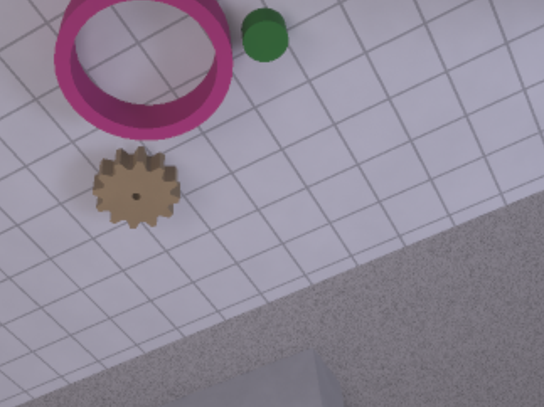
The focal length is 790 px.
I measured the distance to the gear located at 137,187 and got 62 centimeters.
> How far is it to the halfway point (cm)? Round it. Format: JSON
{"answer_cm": 31}
